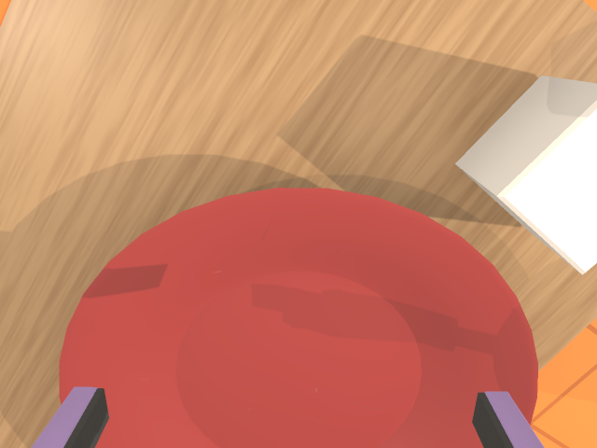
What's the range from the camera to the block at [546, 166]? 13.5 cm
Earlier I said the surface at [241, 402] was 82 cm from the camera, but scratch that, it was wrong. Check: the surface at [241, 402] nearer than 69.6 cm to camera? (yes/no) yes
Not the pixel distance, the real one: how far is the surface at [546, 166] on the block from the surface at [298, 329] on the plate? 11.4 cm
